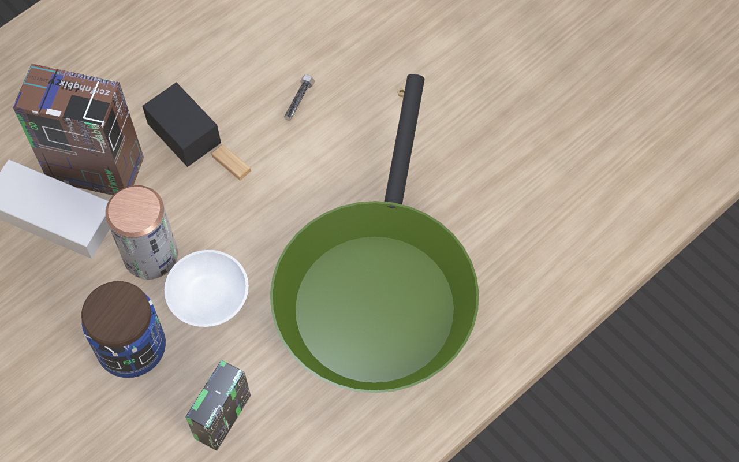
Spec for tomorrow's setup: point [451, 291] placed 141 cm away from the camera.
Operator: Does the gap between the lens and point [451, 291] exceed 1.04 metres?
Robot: yes
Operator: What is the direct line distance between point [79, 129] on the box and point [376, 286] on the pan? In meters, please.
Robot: 0.39
